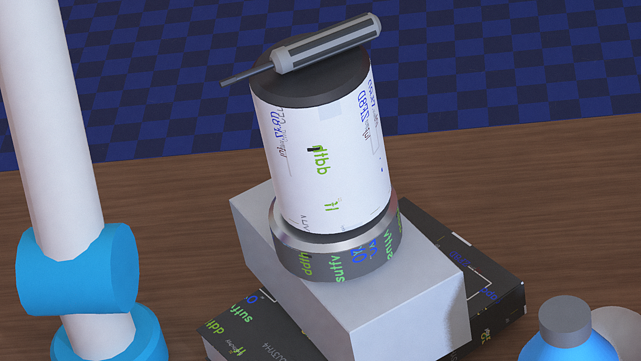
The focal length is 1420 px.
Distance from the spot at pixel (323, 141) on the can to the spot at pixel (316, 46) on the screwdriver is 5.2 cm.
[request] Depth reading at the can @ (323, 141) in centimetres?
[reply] about 78.2 cm
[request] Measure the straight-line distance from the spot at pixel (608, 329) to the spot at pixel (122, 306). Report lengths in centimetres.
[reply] about 29.8 cm
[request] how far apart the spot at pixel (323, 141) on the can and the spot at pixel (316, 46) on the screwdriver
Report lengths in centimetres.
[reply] 5.2 cm
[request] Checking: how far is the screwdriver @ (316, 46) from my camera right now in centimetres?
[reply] about 78.1 cm
